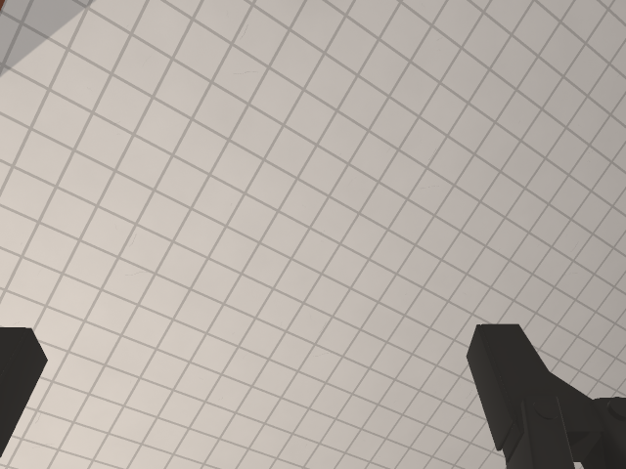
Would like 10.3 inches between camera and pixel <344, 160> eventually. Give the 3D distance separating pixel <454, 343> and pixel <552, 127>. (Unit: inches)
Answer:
9.3 inches.
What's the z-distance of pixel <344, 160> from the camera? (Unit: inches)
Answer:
17.1 inches.
